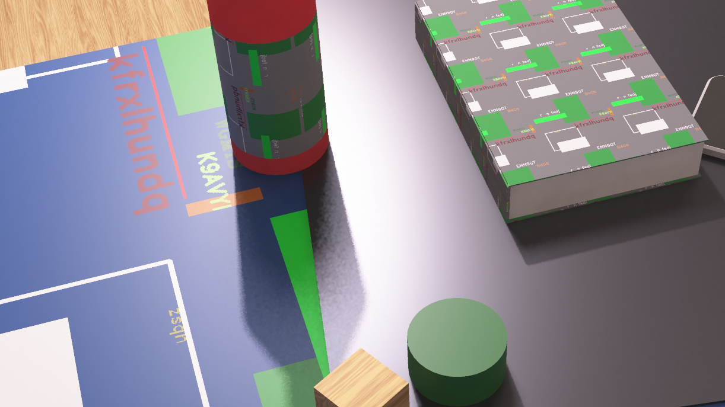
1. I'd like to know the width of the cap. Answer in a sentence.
It's about 5.4 cm across.
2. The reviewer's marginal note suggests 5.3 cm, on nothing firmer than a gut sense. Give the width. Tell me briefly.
5.4 cm or so.
